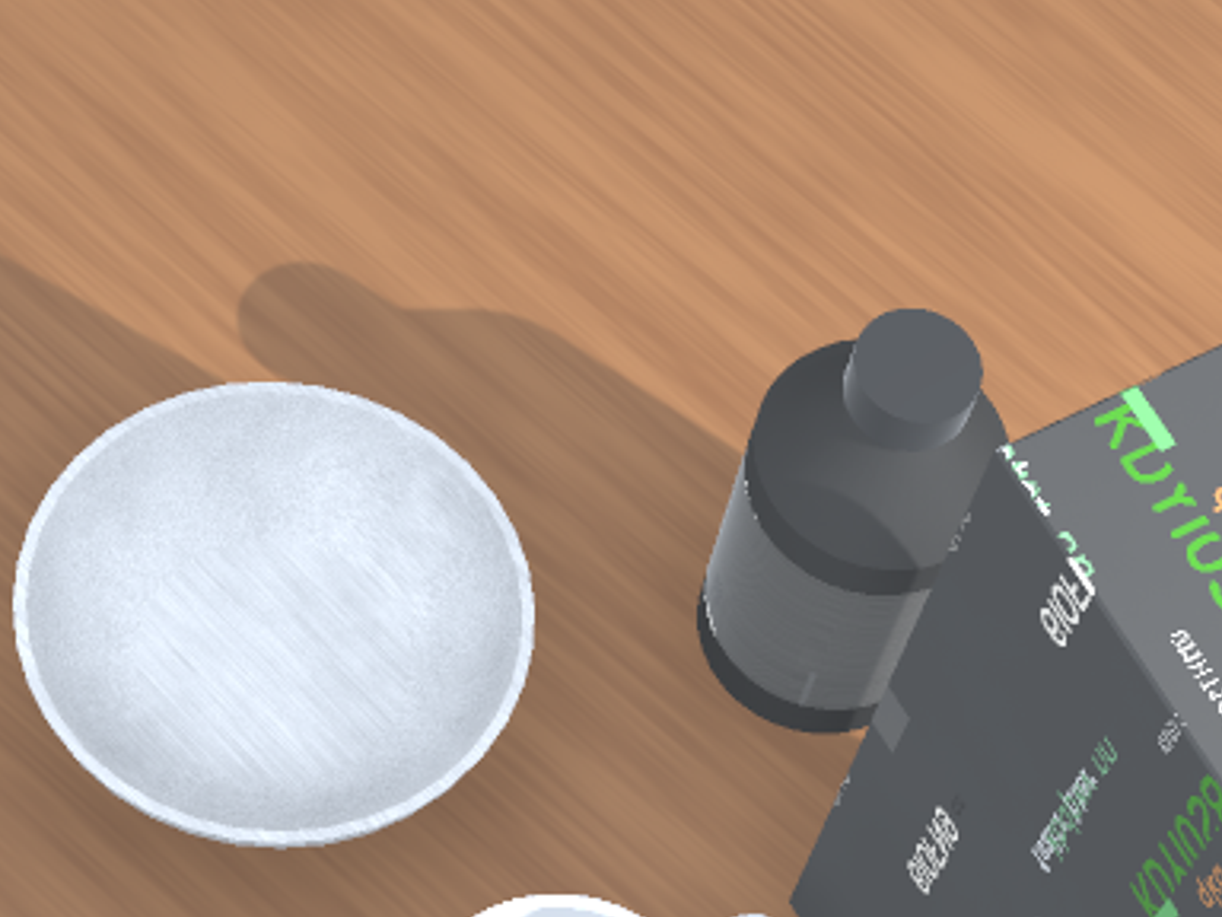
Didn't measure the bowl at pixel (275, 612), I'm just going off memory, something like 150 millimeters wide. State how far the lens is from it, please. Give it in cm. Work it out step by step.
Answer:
Physical span ≈ 12.5 cm
Edges: (14, 614), (533, 614)
Span in the image = 533 - 14 = 519 px
Focal length ≈ 3390 px
Distance from the camera = focal length * physical span / span in the image = 3390 * 12.5 / 519 = 81.6 cm
